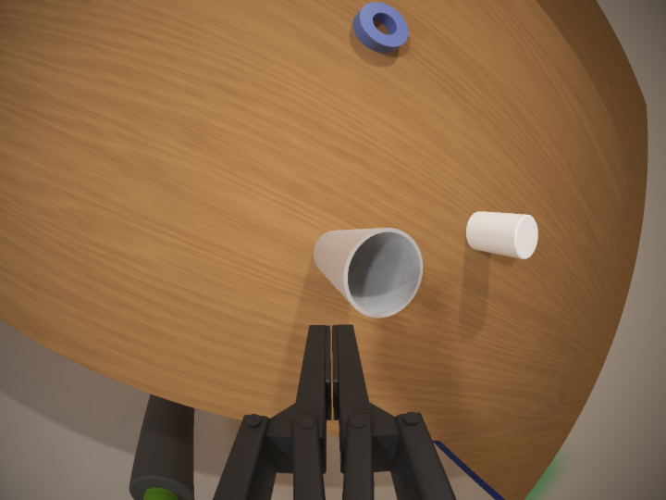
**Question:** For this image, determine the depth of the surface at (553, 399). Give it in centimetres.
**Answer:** about 60.6 centimetres

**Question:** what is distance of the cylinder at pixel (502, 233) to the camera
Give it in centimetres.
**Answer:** about 32.2 centimetres

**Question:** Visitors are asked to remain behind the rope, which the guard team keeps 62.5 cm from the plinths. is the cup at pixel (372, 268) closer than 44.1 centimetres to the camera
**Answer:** yes

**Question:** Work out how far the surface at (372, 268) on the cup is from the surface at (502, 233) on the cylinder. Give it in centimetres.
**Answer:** about 16.8 centimetres

